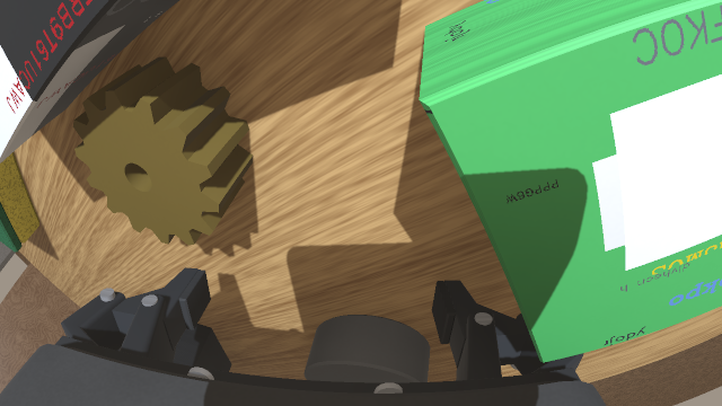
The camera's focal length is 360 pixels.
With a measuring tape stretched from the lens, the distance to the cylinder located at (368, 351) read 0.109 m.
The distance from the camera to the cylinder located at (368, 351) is 0.109 m.
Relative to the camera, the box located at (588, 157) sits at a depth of 0.032 m.
